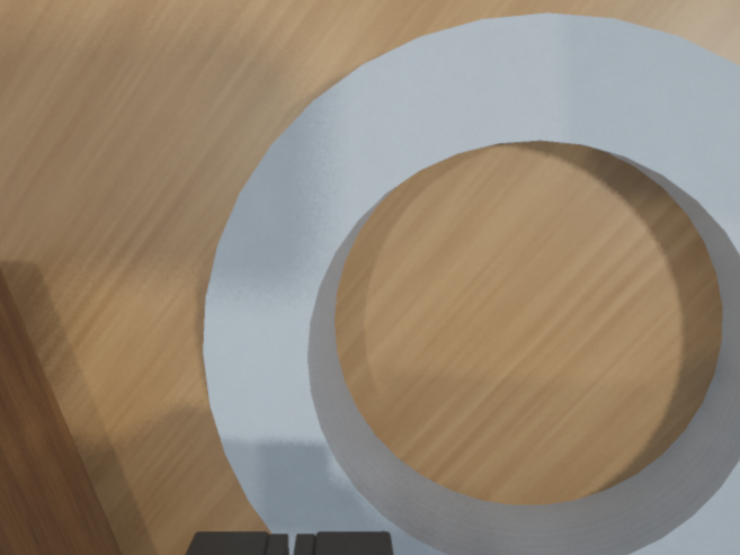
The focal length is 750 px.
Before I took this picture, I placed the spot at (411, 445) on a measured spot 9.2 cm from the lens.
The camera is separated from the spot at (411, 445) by 9.2 cm.
